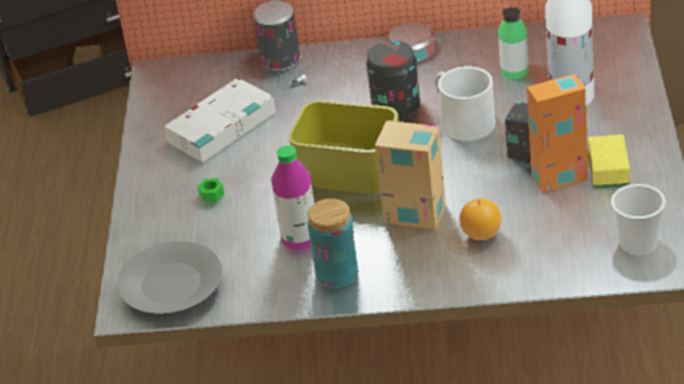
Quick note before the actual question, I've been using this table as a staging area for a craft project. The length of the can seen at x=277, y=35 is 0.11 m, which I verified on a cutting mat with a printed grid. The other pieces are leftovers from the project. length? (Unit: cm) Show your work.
Actual span ≈ 11.0 cm (as stated)
There's nothing to calculate: the length is 11.0 cm.
